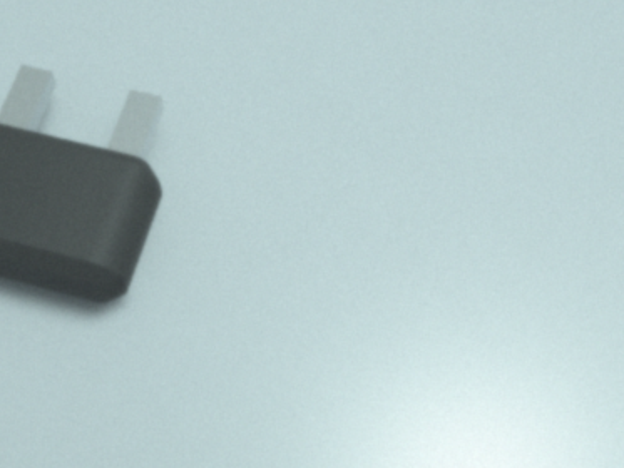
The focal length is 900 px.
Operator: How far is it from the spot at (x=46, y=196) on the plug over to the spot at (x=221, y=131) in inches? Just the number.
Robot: 1.6
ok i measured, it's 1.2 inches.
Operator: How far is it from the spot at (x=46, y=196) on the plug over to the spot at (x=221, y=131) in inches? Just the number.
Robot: 1.2
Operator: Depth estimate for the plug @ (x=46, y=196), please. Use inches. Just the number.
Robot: 4.6
